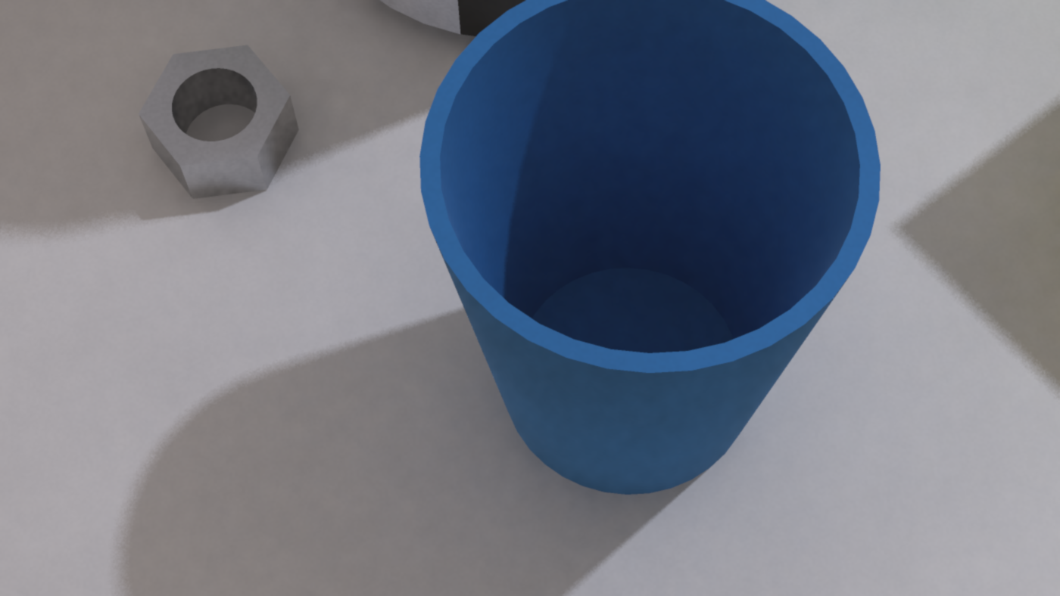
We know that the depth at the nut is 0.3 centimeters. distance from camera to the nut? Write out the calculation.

0.3 centimeters can't be right, so I'll go by the picture.
Real span ≈ 2.9 cm
Edge pixels: (145, 131), (294, 112)
Apparent span = √((294 − 145)² + (131 − 112)²) = 150 px
Focal length ≈ 1770 px
Depth = focal length × real span / apparent span = 1770 × 2.9 / 150 = 34.2 cm
